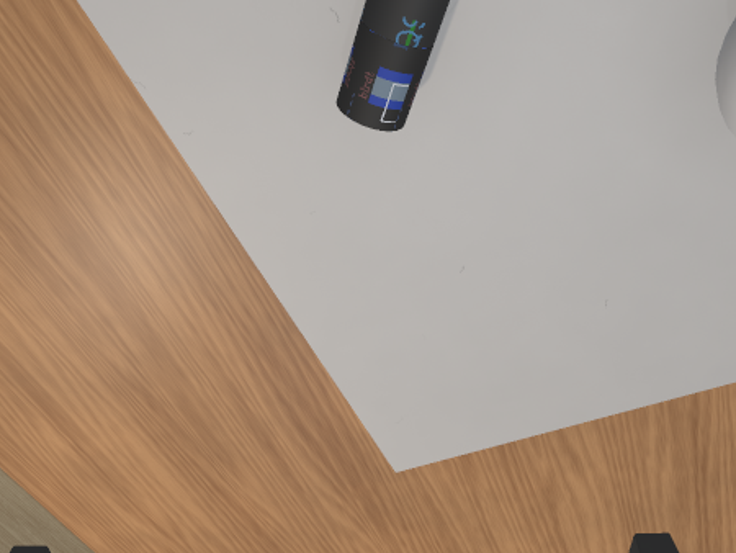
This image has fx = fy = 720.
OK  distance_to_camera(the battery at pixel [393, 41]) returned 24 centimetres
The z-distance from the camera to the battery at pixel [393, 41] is 24 centimetres.
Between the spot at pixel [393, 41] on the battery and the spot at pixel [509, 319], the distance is 15 centimetres.
